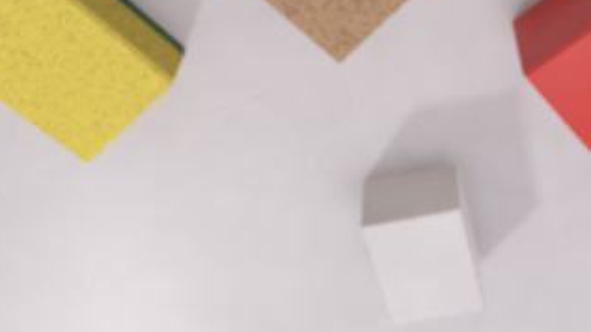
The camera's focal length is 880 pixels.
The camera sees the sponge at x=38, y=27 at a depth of 15.2 in.
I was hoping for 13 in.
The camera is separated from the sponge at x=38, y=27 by 15.2 in.
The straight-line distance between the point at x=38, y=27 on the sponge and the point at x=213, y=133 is 3.9 in.
